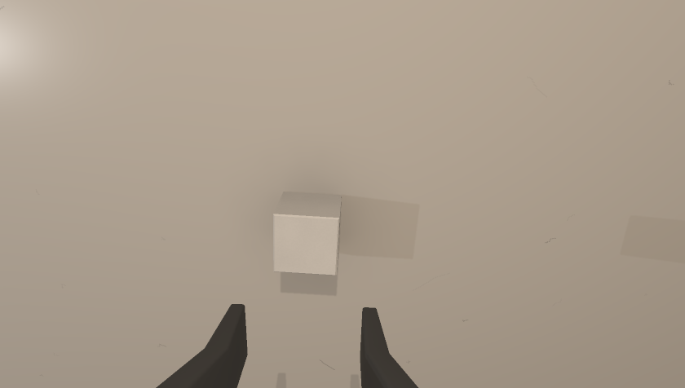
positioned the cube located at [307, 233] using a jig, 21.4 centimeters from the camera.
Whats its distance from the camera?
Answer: 21.4 centimeters
